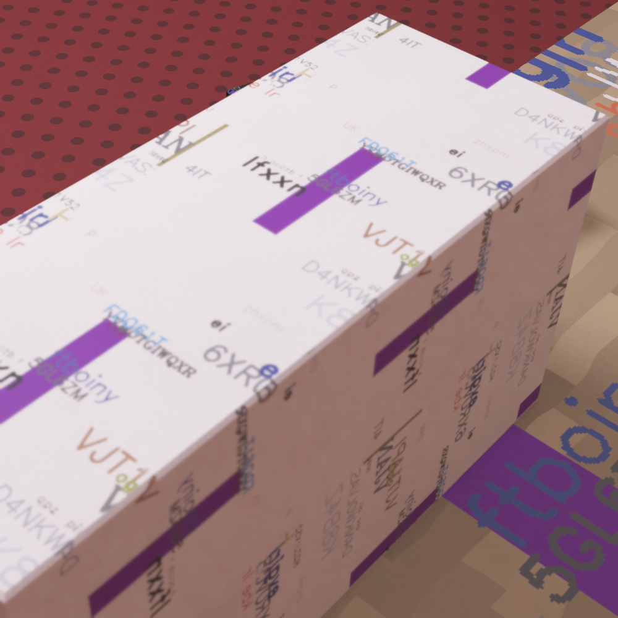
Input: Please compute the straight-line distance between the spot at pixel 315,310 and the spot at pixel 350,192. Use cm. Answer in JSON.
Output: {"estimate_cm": 3.5}
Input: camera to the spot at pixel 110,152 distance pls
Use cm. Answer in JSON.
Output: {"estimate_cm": 39.1}
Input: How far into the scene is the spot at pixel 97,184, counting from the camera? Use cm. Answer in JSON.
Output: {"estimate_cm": 22.6}
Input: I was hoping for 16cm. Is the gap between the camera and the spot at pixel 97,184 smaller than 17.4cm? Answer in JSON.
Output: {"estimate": false}
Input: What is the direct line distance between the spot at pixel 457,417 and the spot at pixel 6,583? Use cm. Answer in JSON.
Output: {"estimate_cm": 13.4}
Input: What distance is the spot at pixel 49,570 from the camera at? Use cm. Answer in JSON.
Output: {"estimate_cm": 16.3}
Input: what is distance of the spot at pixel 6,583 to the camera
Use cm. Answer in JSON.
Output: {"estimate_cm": 16}
